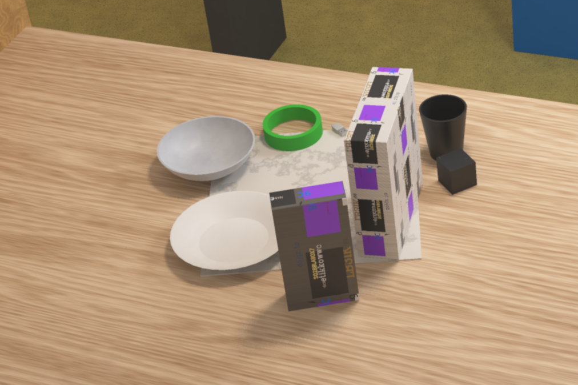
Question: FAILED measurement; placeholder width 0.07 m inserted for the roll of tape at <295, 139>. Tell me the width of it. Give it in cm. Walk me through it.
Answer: Distance from the camera ≈ 240.8 cm
Edges: (264, 131), (321, 123)
Span in the image = √((321 − 264)² + (131 − 123)²) = 58 px
Focal length ≈ 1570 px
Real span = distance from the camera × span in the image / focal length = 240.8 × 58 / 1570 = 8.9 cm
